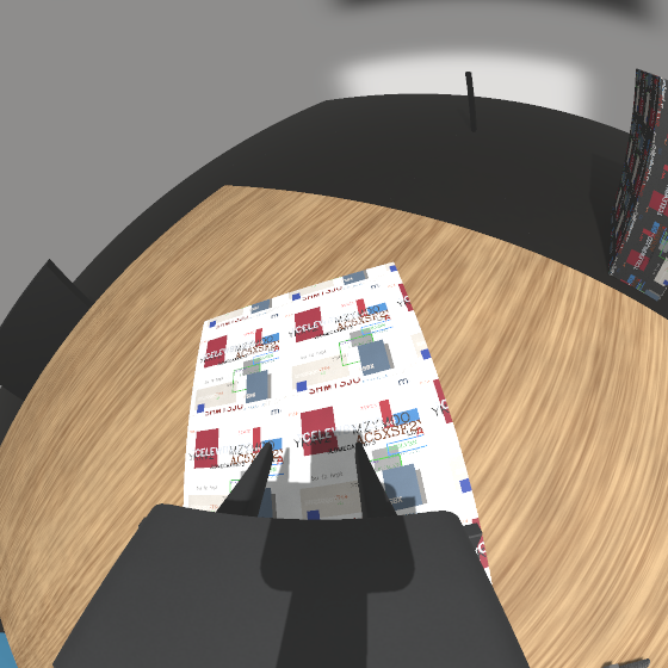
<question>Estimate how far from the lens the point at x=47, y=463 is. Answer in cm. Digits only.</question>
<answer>25.4</answer>
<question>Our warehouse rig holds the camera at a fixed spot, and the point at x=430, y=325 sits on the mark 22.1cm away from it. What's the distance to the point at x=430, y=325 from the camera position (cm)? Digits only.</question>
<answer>22.1</answer>
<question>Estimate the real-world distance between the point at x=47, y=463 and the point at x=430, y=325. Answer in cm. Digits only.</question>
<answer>53.4</answer>
